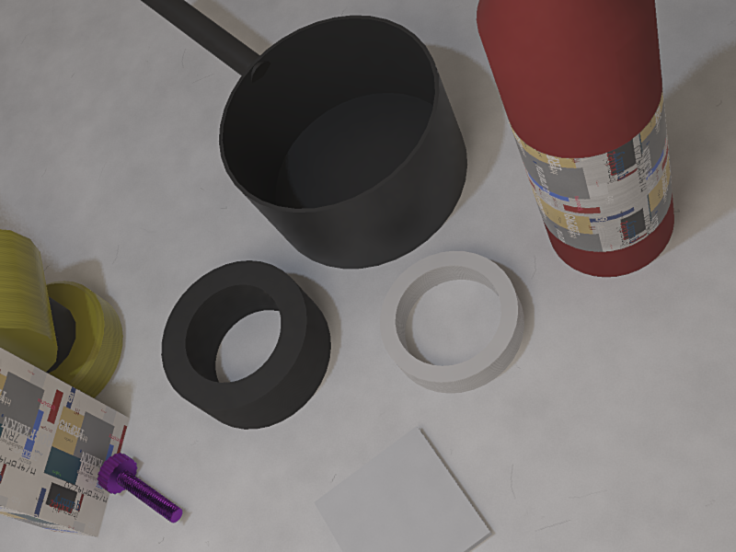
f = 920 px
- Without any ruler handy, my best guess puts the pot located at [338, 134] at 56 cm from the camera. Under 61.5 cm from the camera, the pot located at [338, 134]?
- no
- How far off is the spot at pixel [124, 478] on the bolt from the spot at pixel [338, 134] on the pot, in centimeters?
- 32.1 cm
